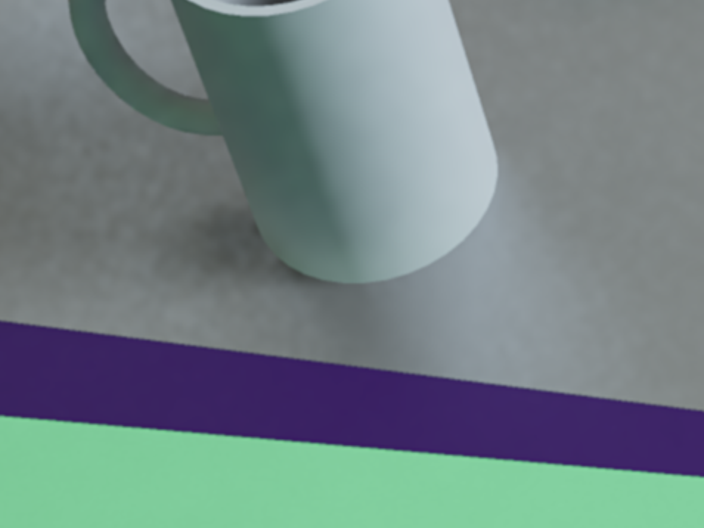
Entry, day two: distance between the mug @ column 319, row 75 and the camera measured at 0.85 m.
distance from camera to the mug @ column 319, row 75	0.85 m
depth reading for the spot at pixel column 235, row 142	0.88 m
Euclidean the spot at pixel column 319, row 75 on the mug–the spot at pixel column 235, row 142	0.036 m
